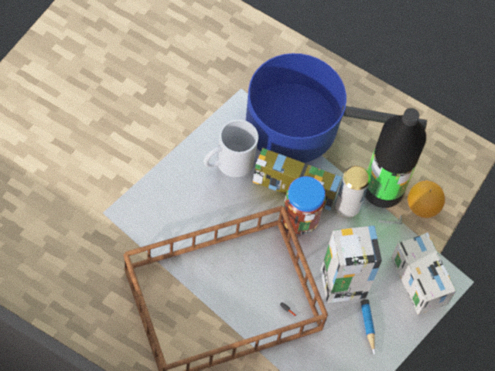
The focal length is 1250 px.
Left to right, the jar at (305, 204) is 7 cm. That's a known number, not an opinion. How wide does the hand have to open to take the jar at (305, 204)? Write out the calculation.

Actual size = 7.0 cm (your figure)
Answer: 7.0 cm
